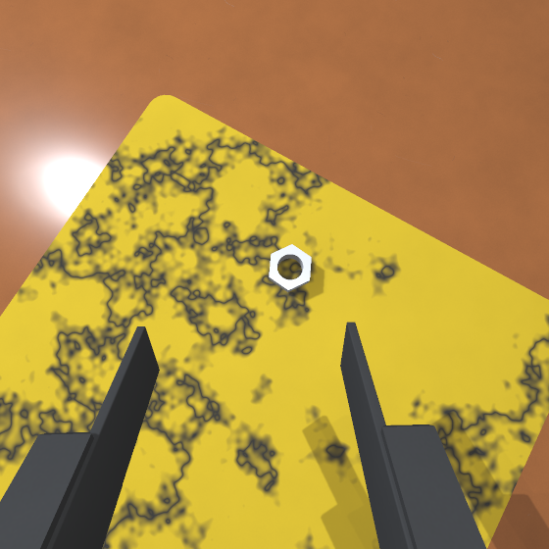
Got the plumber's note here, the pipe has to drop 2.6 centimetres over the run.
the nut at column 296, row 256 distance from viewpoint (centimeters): 21.3
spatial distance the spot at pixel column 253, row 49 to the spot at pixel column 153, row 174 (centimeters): 12
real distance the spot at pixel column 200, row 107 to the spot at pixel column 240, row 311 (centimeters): 15.1
